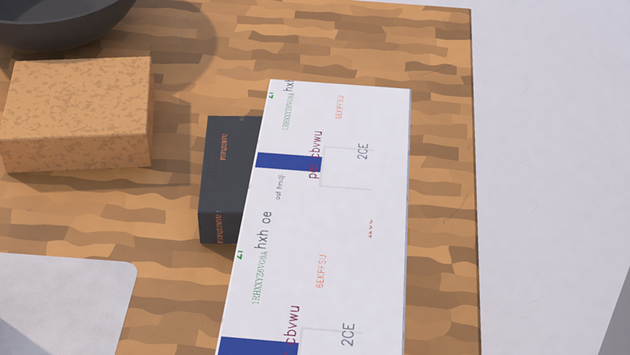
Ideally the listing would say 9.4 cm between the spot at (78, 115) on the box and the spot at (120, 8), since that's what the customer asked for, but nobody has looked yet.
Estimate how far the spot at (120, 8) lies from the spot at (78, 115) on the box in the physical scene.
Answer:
About 10.5 cm
